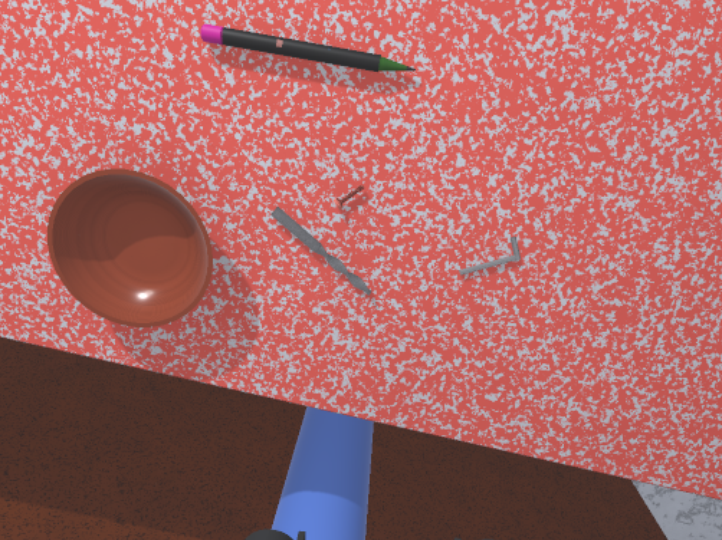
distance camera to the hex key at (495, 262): 335 mm
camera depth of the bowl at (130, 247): 347 mm
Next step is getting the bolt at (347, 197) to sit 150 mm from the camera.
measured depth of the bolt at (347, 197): 327 mm
